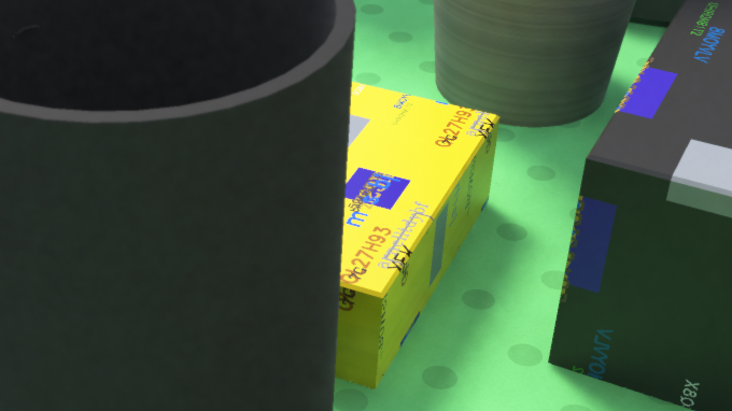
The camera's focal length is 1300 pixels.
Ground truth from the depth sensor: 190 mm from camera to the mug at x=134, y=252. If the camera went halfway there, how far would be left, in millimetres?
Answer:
95 mm
